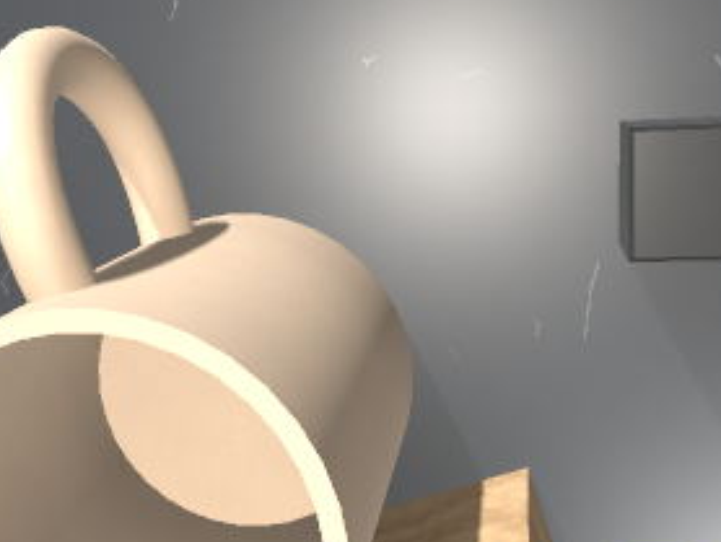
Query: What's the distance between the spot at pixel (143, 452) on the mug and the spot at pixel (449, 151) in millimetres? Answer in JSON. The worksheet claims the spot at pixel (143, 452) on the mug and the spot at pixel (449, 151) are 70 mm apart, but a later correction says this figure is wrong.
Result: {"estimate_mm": 85}
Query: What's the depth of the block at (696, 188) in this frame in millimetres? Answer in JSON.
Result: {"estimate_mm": 210}
